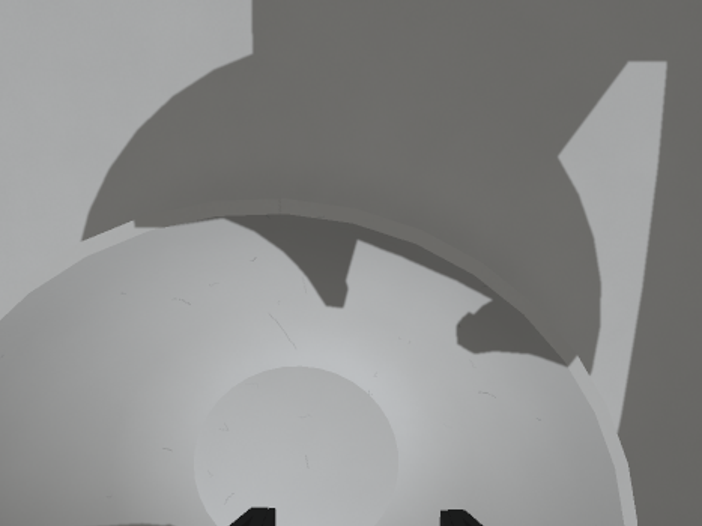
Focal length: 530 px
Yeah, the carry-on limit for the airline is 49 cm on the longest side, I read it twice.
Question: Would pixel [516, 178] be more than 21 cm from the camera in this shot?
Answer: no

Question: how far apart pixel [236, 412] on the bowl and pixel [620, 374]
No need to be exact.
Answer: ~12 cm

